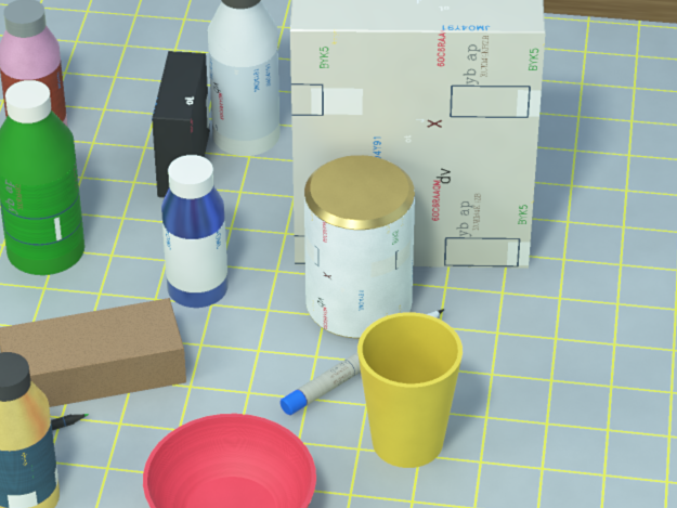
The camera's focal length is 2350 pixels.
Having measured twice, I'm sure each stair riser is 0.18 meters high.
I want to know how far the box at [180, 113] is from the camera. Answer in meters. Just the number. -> 1.68
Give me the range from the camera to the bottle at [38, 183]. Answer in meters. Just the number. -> 1.61
